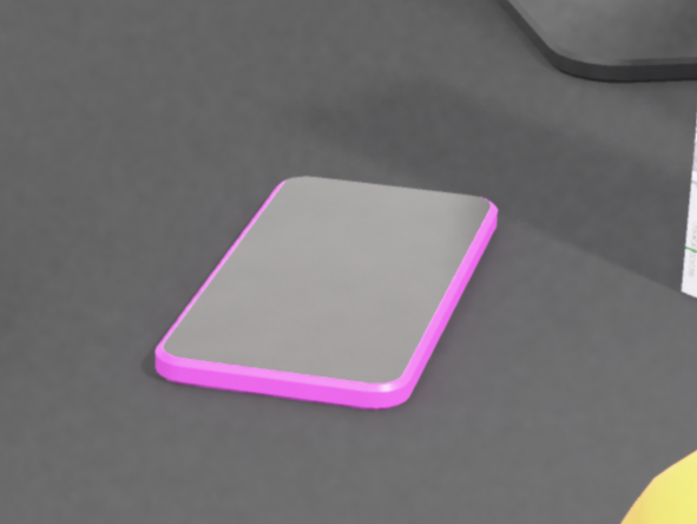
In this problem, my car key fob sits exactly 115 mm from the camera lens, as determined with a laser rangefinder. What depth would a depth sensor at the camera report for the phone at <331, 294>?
I'd say 808 mm.
